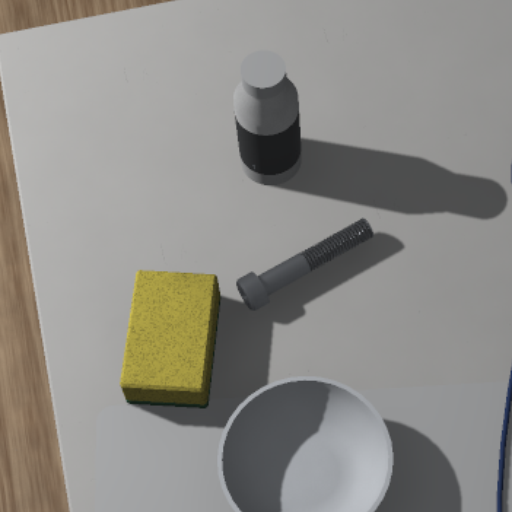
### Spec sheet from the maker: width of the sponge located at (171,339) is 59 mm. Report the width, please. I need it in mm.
59 mm

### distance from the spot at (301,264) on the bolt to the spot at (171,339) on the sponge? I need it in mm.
106 mm

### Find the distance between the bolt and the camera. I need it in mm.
957 mm

